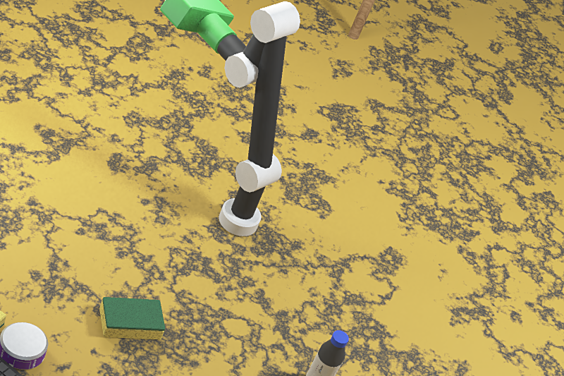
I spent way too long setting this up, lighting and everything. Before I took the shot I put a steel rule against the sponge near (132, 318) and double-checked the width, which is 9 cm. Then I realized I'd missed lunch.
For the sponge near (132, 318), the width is 9 cm.
